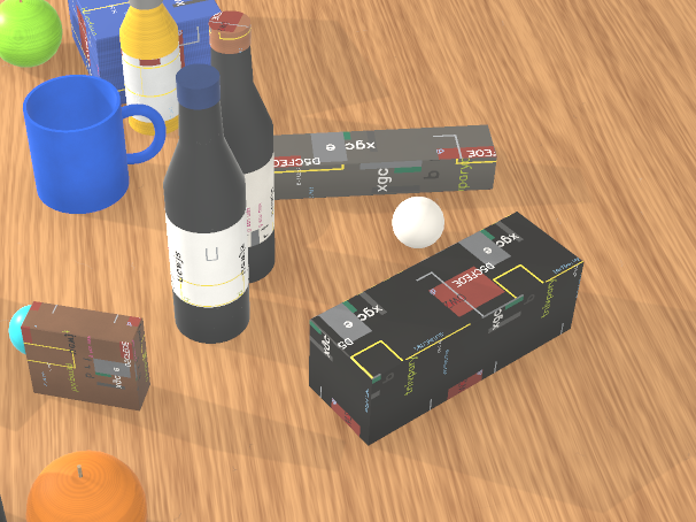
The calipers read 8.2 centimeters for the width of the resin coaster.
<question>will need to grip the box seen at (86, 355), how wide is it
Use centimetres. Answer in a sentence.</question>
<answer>I'd estimate 9.1 centimeters.</answer>
